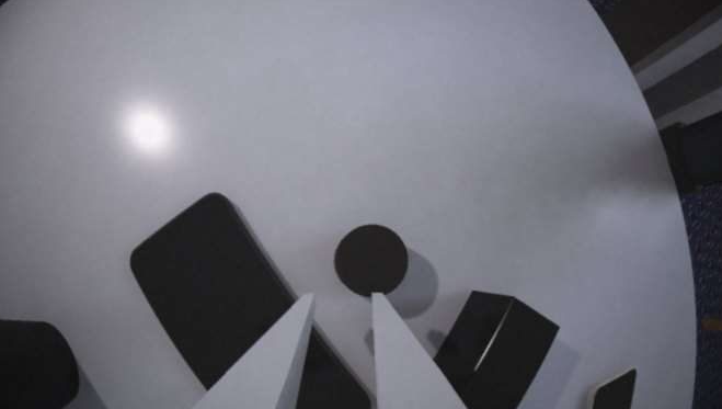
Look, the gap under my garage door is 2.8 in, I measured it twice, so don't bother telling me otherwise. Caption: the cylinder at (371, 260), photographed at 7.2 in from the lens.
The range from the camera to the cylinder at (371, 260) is 7.2 in.
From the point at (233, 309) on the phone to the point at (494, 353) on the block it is 6.2 in.
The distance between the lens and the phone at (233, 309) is 7.1 in.
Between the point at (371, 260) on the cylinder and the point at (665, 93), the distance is 69.3 in.
